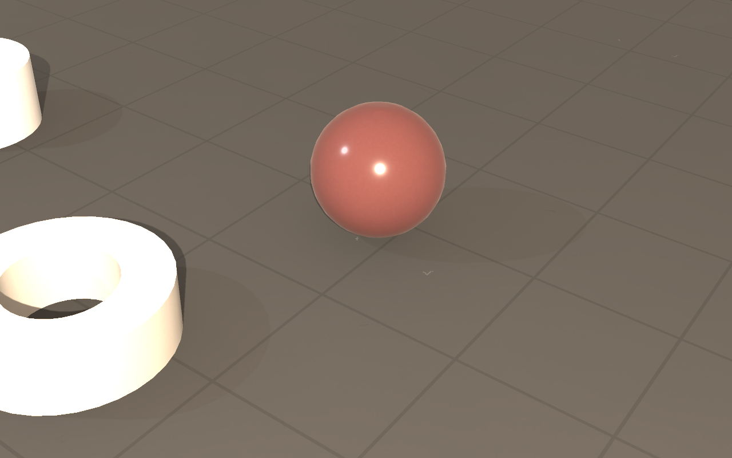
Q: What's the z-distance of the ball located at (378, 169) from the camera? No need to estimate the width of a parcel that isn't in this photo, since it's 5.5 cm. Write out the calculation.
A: True span ≈ 4.1 cm
Edges: (330, 217), (426, 122)
Apparent span = √((426 − 330)² + (217 − 122)²) = 135 px
Focal length ≈ 910 px
Distance from the camera = focal length × true span / apparent span = 910 × 4.1 / 135 = 27.6 cm
